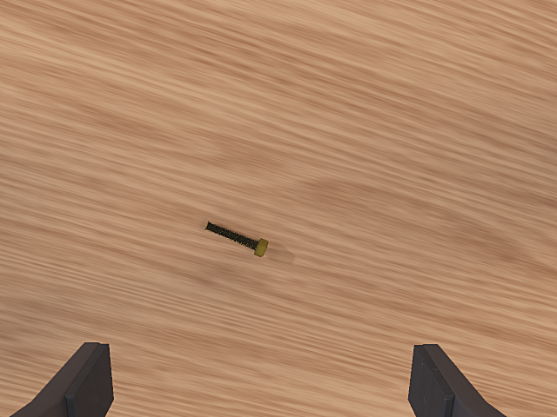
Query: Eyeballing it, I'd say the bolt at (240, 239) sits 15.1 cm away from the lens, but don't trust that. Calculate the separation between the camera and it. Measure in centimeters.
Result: 19.5 centimeters
